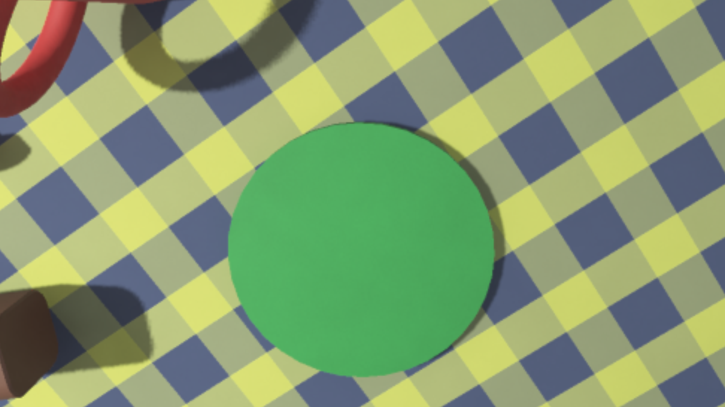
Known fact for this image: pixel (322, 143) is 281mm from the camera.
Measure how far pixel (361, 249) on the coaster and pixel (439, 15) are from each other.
It comes to 91mm.

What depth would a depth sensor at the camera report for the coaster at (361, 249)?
The depth is 290mm.

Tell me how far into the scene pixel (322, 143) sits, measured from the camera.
From what you told me, 281mm.

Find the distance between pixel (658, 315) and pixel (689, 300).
It comes to 13mm.

